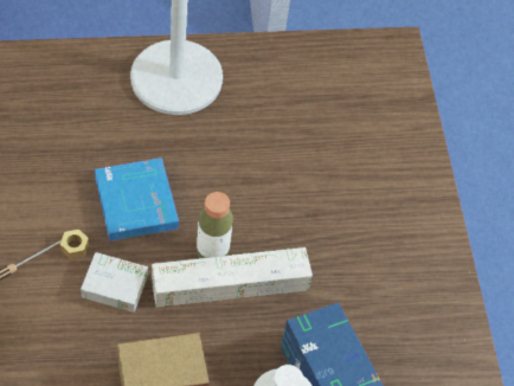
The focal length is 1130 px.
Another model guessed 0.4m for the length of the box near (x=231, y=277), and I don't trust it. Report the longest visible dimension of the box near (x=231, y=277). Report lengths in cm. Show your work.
Distance from the camera ≈ 141.1 cm
Edges: (153, 285), (309, 268)
Apparent span = √((309 - 153)² + (285 - 268)²) = 157 px
Real span = distance from the camera × apparent span / focal length = 141.1 × 157 / 1130 = 19.6 cm
